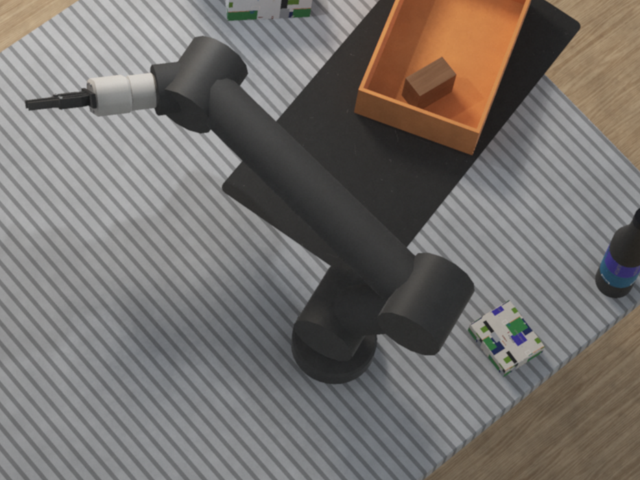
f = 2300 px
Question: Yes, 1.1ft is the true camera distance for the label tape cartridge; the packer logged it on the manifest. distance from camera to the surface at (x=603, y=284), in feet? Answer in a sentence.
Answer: The camera is 11.6ft from the surface at (x=603, y=284).

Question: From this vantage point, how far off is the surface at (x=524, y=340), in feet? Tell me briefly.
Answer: About 11.4ft from the camera.

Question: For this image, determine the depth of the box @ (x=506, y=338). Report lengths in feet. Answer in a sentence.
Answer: I'd say 11.4ft.

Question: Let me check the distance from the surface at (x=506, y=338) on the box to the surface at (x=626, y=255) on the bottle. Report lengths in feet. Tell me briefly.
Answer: approx 0.7ft

